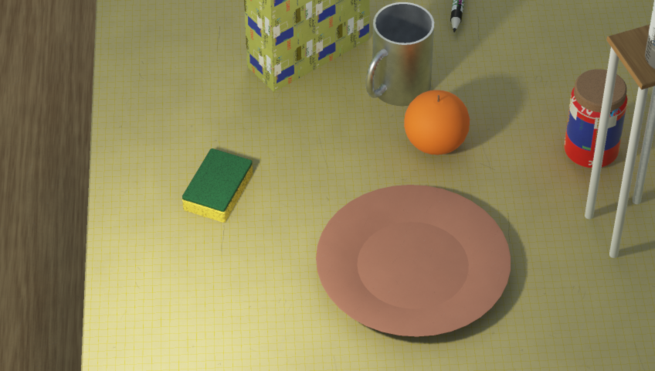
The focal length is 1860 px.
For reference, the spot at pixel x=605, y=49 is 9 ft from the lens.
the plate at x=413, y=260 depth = 8.1 ft
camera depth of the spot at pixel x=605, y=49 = 9 ft
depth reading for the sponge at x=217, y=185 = 8.3 ft
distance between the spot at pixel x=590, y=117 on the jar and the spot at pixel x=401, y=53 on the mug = 0.9 ft
